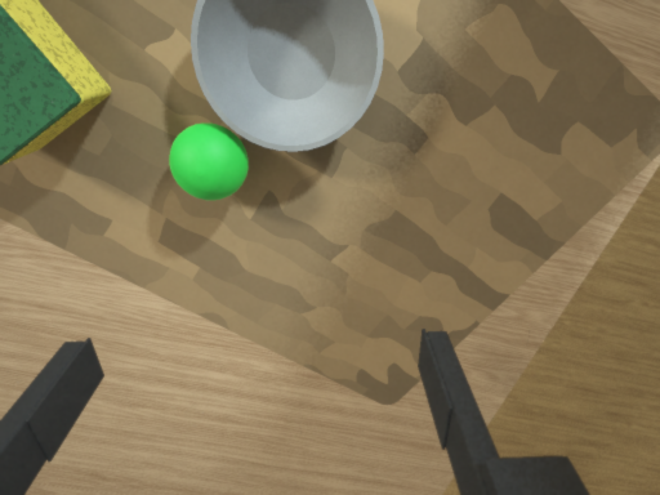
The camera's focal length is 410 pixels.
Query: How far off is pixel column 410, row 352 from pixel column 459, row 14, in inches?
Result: Straight line: 9.3 in.
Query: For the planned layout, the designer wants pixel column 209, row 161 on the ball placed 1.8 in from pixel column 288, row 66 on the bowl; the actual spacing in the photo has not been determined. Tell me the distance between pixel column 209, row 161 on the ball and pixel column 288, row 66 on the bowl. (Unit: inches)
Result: Estimated: 2.7 in.
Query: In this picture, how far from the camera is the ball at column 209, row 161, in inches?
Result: 8.3 in, roughly.
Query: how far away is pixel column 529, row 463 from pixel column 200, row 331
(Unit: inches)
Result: I'd say 10.8 in.
